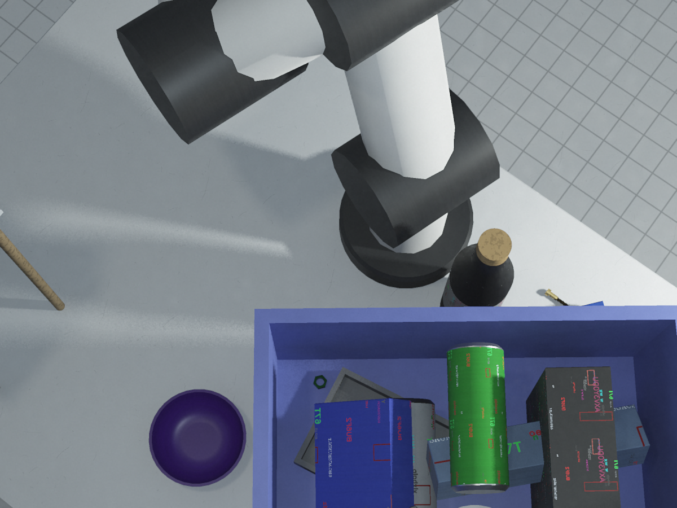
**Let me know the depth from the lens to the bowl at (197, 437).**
about 126.1 cm

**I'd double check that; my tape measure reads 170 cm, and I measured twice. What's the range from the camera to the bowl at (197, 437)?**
170 cm

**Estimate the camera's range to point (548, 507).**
about 148.9 cm

